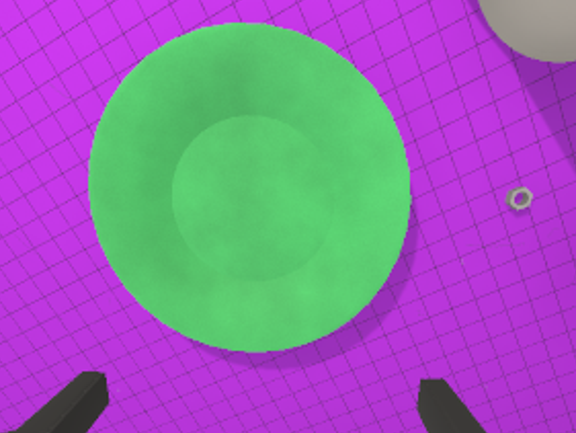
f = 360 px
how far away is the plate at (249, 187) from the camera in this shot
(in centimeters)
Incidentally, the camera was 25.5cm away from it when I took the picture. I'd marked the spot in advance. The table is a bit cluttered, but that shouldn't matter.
25.5cm

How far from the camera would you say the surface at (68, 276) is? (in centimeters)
27.8cm

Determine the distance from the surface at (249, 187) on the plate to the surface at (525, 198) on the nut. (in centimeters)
18.8cm

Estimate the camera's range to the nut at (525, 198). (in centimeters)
24.6cm

